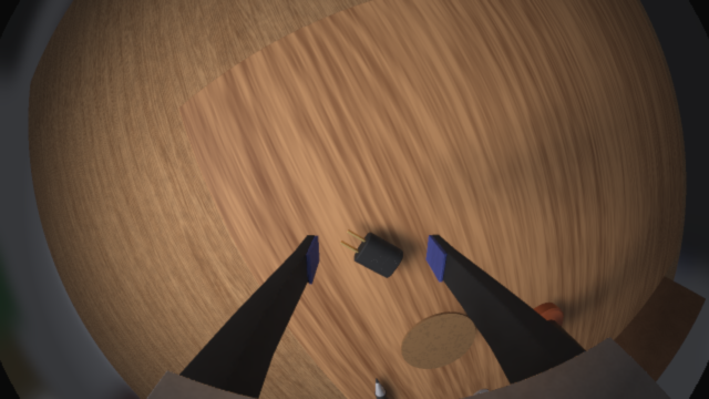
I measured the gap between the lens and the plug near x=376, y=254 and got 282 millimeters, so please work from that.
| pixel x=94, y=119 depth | 1445 millimeters |
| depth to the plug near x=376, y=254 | 282 millimeters |
